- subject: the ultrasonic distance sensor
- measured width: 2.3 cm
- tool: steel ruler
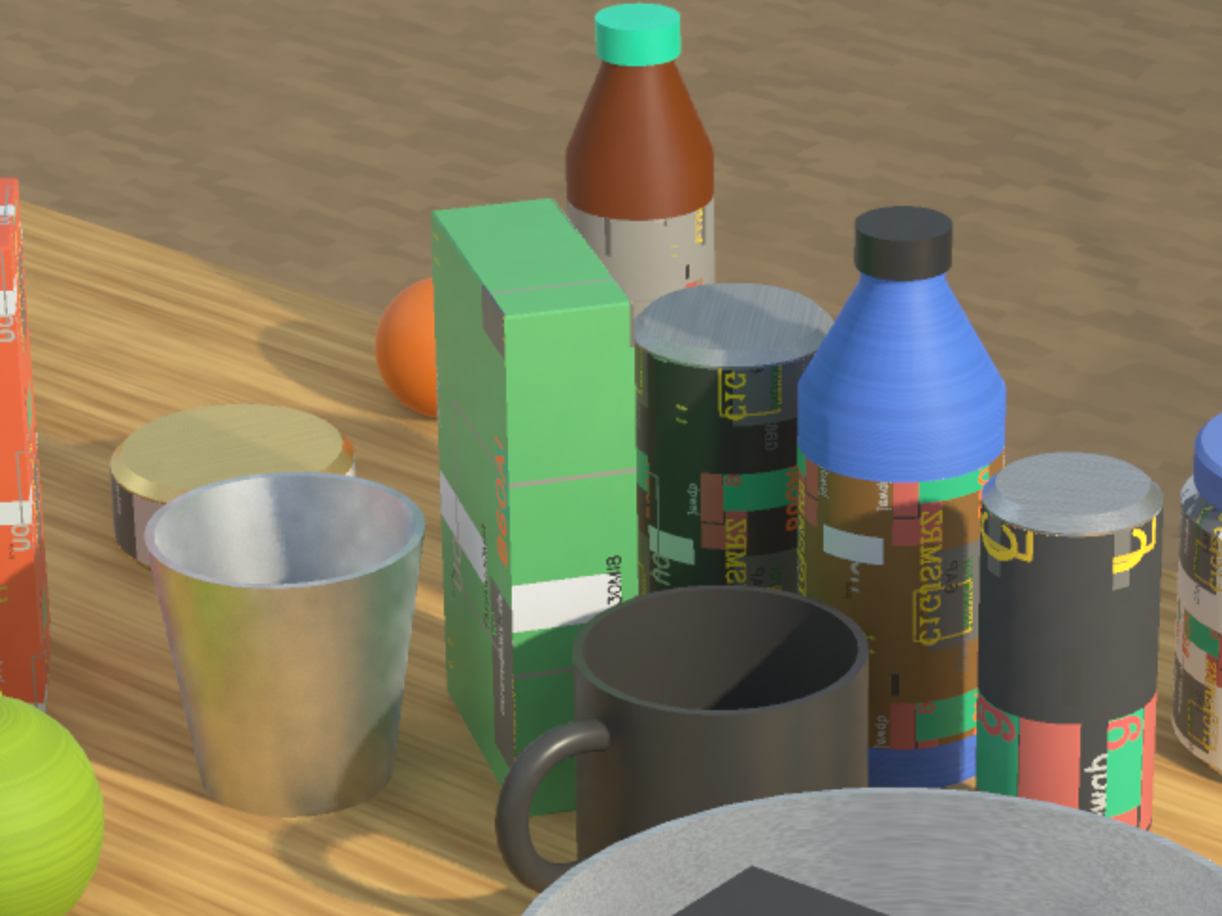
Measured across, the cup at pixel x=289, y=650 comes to 7 cm.
